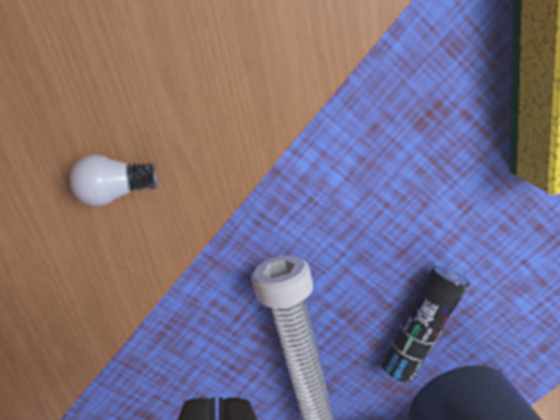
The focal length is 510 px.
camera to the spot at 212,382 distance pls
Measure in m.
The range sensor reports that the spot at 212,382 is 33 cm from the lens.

0.33

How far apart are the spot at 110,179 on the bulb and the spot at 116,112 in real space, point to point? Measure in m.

0.036

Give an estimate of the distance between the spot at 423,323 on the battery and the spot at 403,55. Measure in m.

0.154

